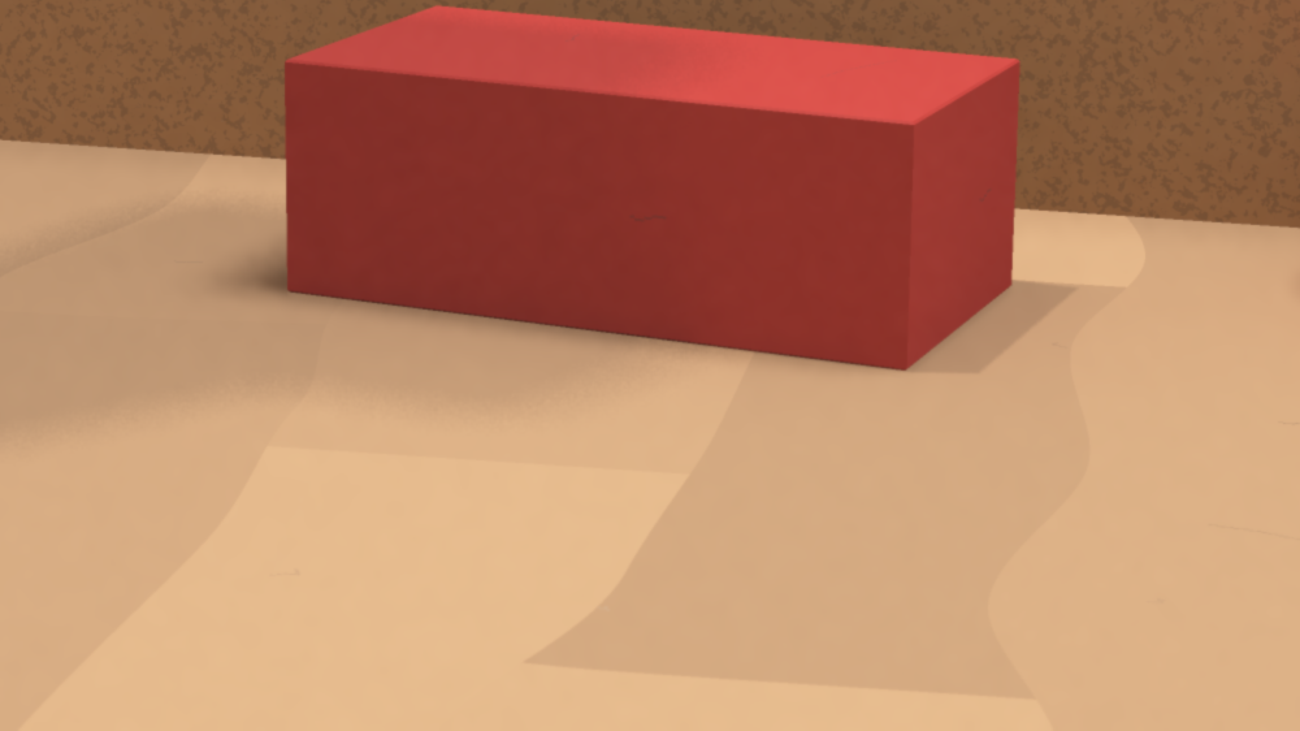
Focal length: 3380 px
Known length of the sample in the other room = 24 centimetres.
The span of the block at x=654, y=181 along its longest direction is 10 centimetres.
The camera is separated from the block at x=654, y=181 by 46 centimetres.
